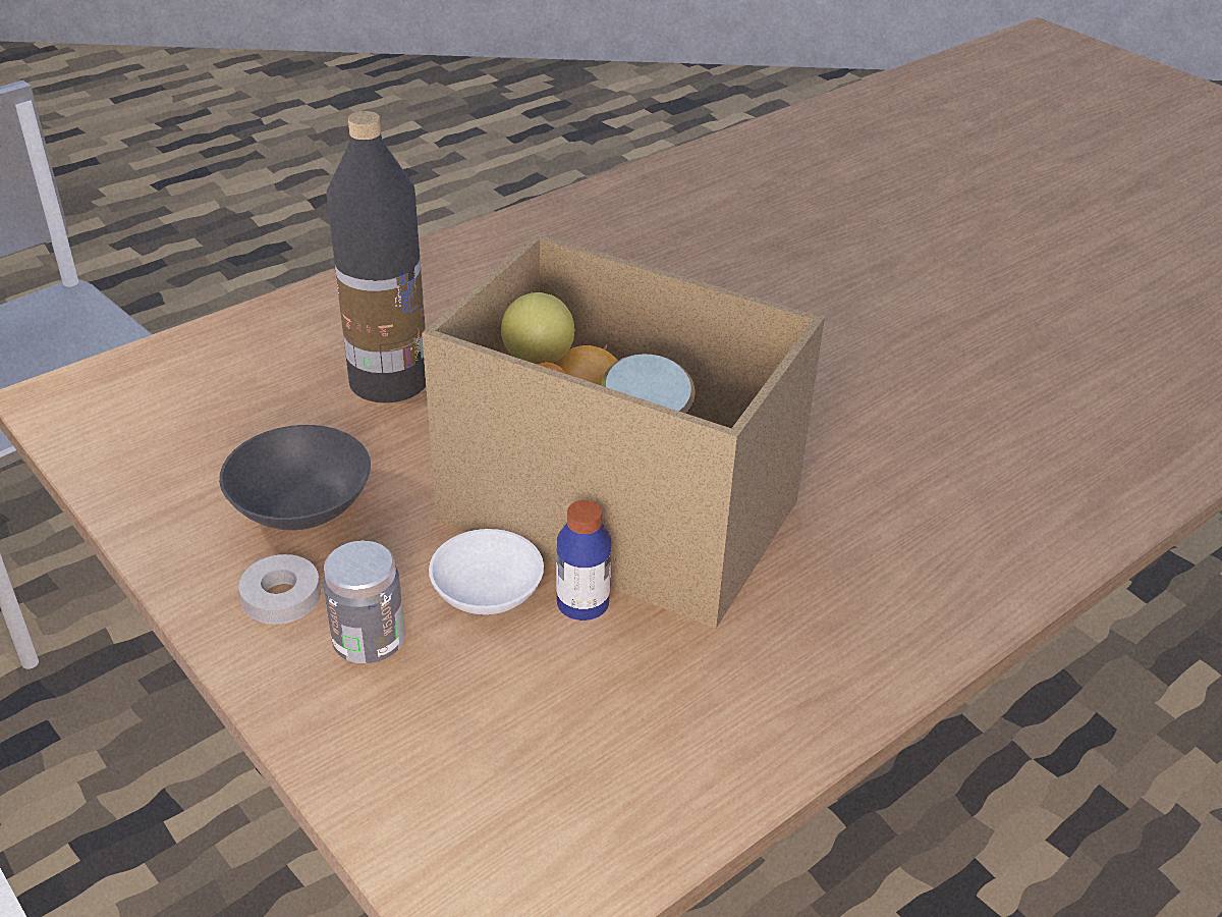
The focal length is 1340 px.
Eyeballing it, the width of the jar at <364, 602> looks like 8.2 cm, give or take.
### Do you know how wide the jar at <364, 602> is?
6.1 cm or so.

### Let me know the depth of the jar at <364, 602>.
111.3 cm from the camera.

